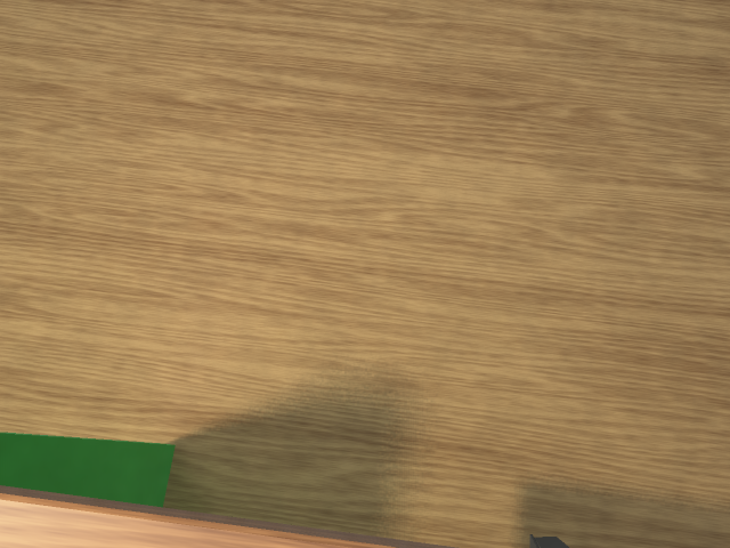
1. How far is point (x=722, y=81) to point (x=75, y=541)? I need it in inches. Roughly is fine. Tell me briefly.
roughly 59 inches
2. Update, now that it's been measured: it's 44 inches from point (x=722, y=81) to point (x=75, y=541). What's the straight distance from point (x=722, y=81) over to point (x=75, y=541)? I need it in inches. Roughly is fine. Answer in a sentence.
You said it's 44 inches.
